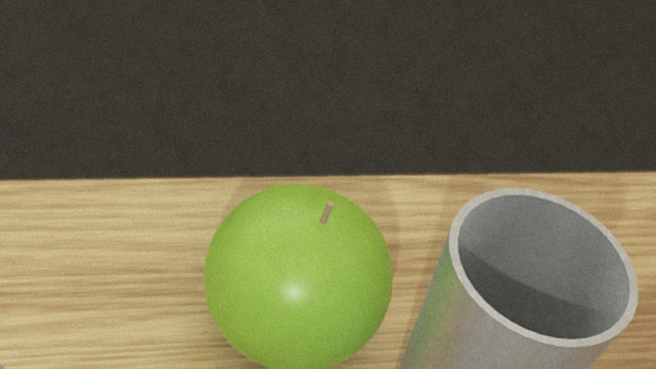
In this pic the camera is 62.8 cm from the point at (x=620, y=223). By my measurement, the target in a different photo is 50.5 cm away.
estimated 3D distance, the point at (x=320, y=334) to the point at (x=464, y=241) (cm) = 5.3
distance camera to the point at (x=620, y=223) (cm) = 62.8
